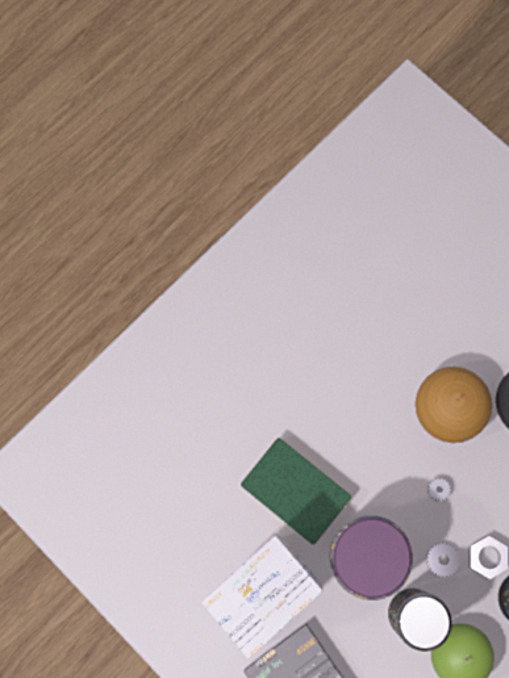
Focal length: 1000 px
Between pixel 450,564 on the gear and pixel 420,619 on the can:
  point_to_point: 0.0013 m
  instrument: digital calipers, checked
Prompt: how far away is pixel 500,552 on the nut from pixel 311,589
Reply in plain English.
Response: 0.245 m

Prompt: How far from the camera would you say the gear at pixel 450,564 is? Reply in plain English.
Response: Close to 1.079 m.

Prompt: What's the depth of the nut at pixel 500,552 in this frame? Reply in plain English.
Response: I'd say 1.067 m.

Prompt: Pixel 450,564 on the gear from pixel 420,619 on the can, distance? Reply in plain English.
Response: I think there's been a mix-up: it looks like 0.141 m, not 0.0013 m.

